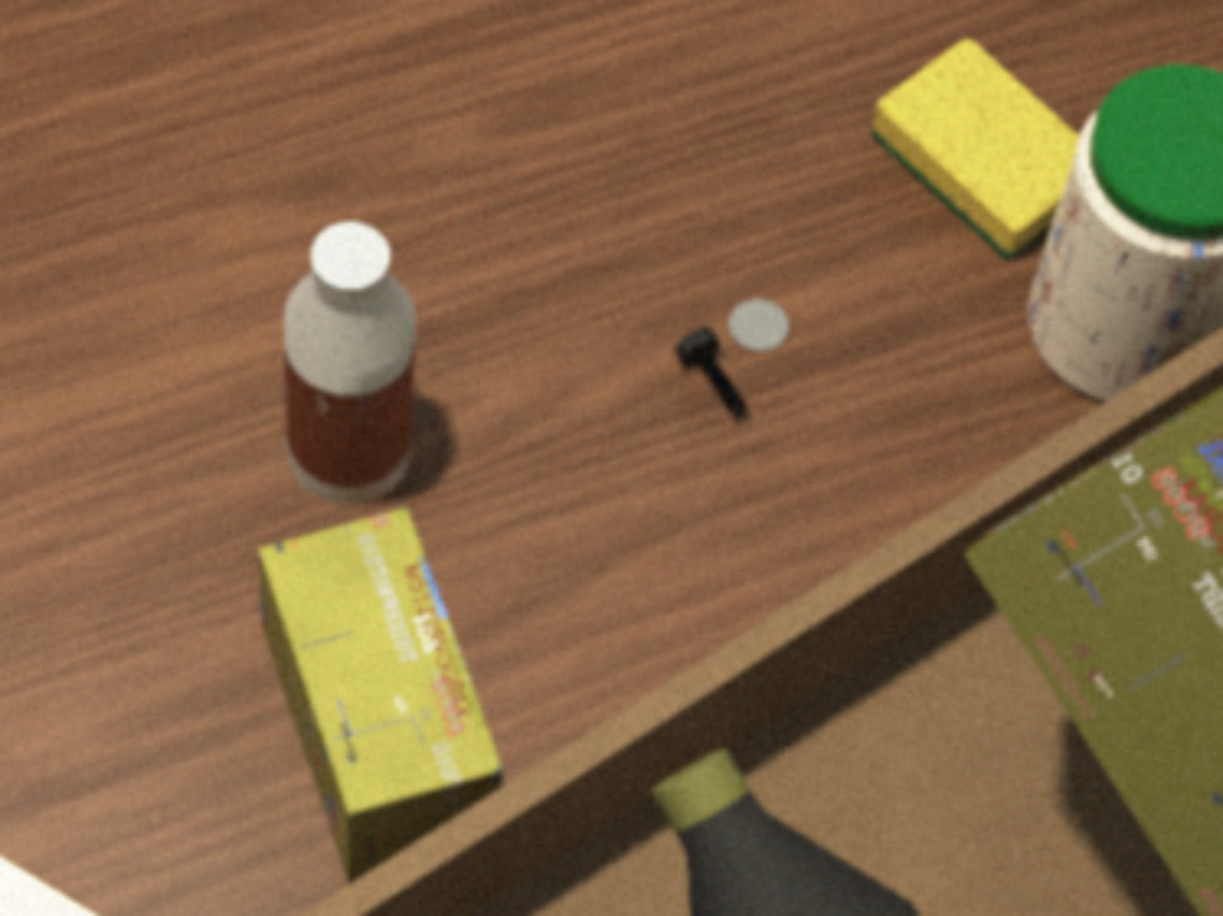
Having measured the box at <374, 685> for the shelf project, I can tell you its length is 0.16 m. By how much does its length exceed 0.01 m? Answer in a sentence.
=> That comes to 0.15 m.
